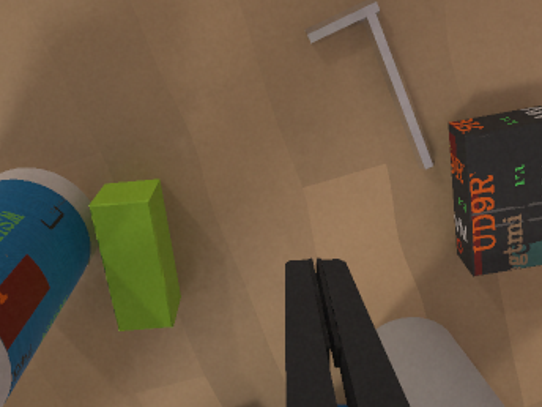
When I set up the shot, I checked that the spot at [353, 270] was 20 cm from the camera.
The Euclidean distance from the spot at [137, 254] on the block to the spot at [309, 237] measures 6.4 cm.
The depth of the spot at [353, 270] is 20 cm.
